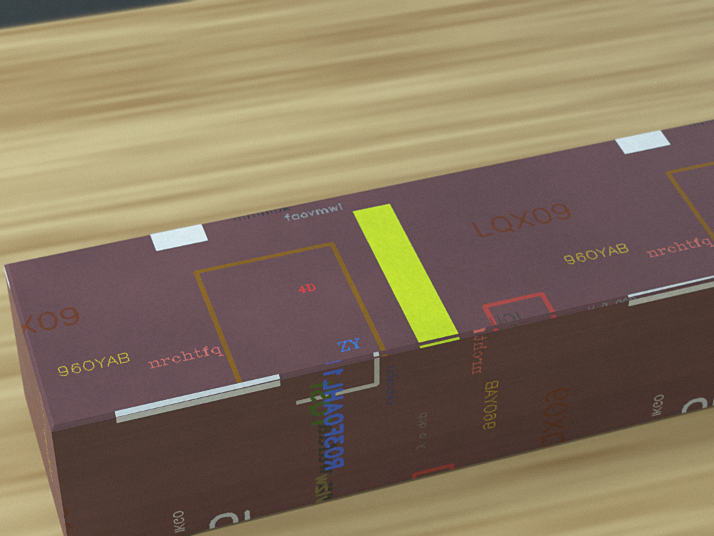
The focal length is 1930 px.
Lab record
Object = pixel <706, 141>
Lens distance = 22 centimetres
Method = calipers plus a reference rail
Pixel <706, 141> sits 22 centimetres from the camera.
